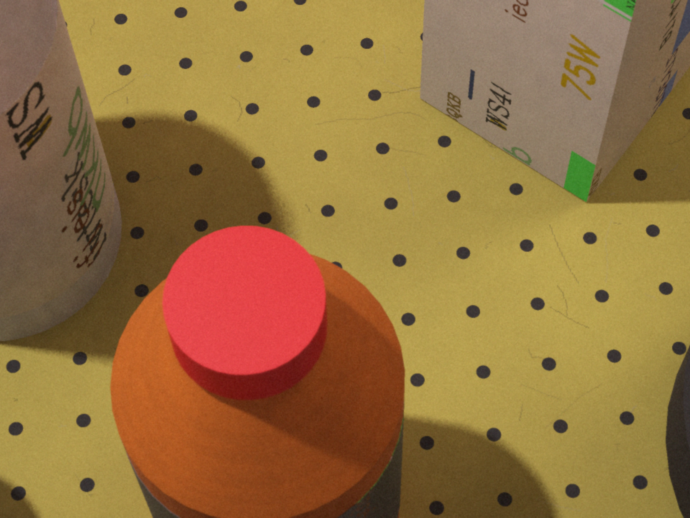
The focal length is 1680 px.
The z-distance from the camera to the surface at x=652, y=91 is 45.4 cm.
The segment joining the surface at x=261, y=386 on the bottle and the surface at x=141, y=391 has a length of 3.5 cm.
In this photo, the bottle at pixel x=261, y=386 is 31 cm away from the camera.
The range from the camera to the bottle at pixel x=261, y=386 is 31 cm.
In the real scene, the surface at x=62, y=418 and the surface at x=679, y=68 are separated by 19.6 cm, point to point.
